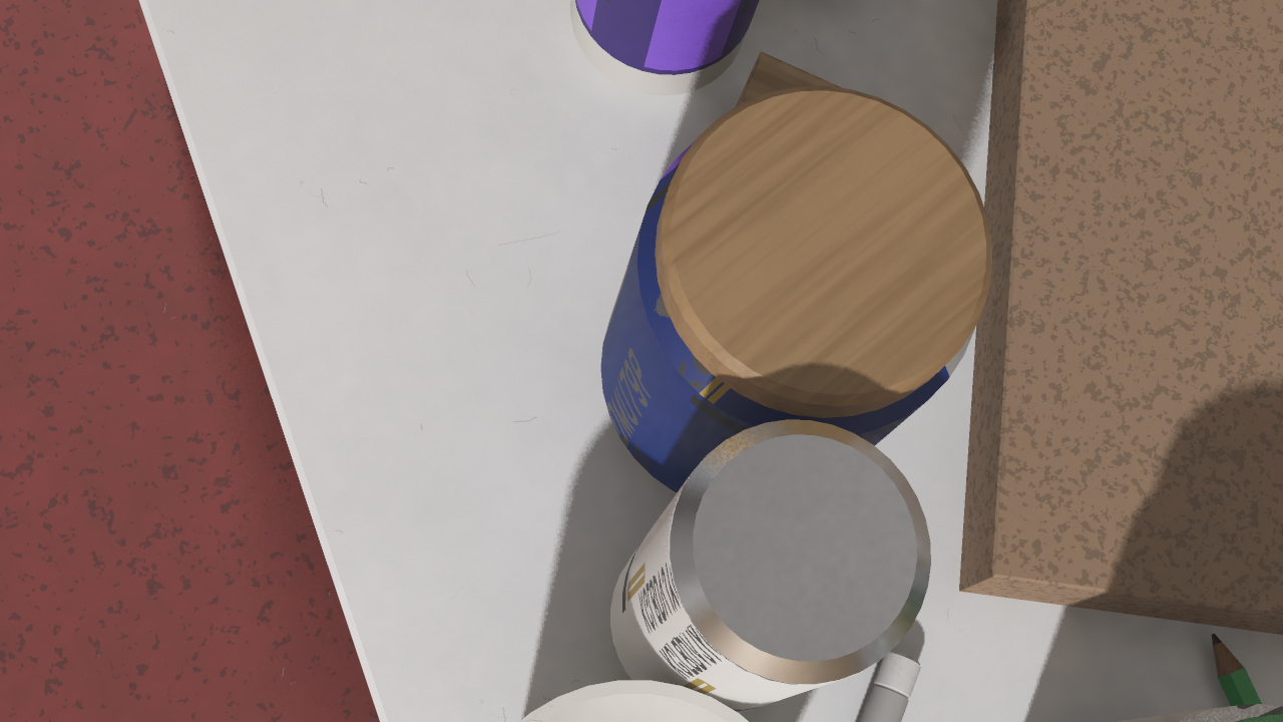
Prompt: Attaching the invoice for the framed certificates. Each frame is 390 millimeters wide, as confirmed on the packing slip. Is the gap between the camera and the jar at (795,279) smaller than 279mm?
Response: No

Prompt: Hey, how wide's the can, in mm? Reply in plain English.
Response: The width across the can works out to 51mm.

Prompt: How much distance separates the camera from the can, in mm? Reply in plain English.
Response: Measured from the camera, the can is 330mm away.

